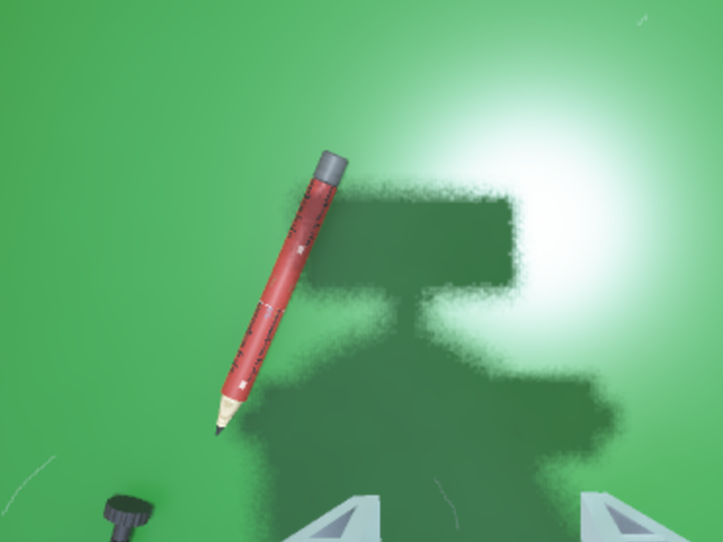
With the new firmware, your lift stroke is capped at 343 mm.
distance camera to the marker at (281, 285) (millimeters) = 375
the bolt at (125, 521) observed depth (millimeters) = 383
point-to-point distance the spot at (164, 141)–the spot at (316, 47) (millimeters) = 78
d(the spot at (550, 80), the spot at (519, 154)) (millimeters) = 34
